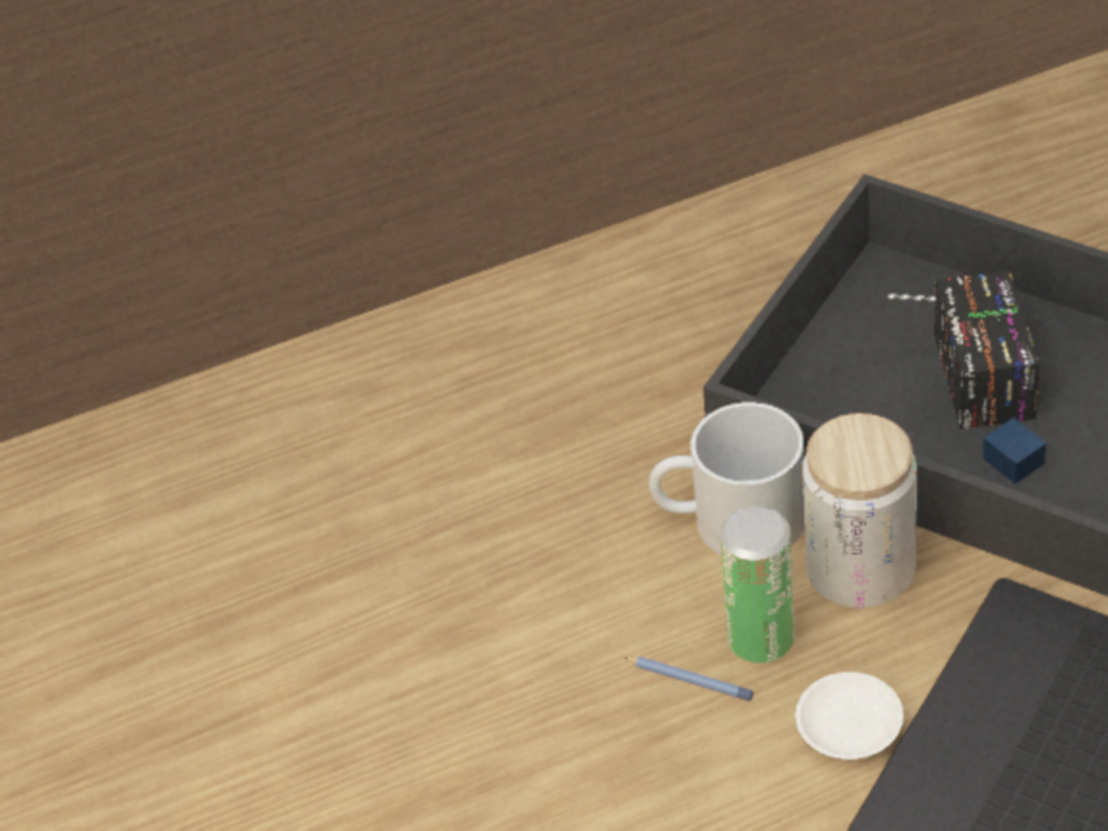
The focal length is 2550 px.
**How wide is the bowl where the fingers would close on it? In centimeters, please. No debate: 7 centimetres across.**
7 centimetres.

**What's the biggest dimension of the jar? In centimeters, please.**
14 centimetres.

